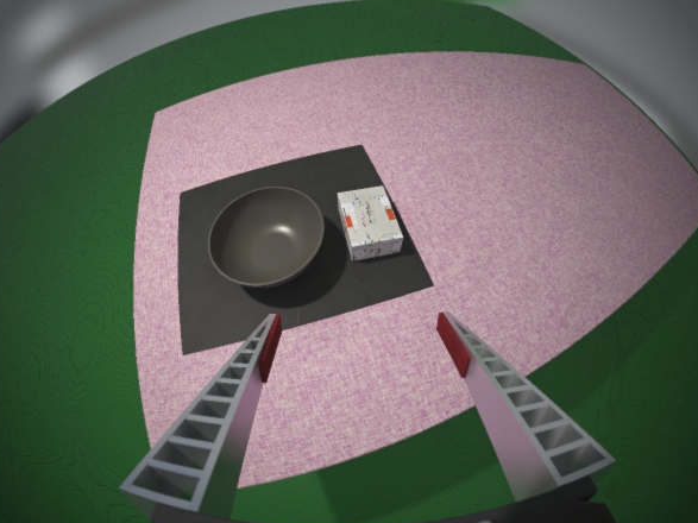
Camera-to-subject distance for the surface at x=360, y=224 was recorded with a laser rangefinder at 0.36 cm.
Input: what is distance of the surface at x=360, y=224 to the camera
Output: Roughly 43.2 cm. The 0.36 cm figure must have the wrong number or unit.
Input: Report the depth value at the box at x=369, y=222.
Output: About 43.3 cm from the camera.
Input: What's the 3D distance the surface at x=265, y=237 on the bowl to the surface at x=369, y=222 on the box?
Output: roughly 16.3 cm
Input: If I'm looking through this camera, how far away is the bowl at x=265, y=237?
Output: Estimated at 46.8 cm.
